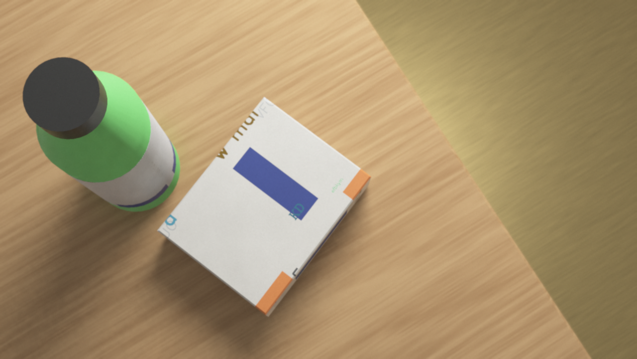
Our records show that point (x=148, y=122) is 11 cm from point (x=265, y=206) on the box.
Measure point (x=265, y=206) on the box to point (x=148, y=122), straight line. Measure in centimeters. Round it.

11 cm

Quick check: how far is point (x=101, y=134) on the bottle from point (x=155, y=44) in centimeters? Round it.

19 cm

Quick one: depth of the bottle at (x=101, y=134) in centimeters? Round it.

45 cm

